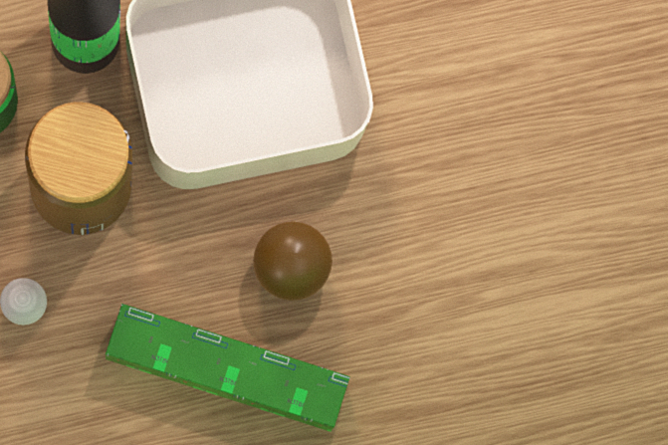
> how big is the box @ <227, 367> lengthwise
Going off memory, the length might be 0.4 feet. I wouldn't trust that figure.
I make the box @ <227, 367> about 0.7 feet.
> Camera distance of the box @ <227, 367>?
Its depth is about 7 feet.
